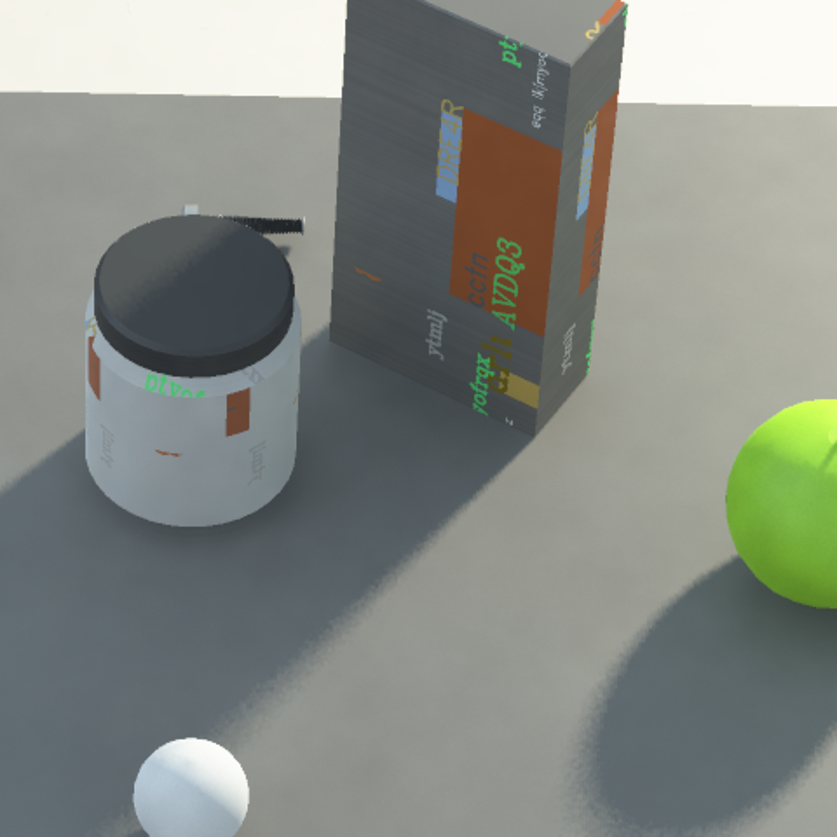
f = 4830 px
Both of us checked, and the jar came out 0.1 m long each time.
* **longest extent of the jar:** 0.1 m
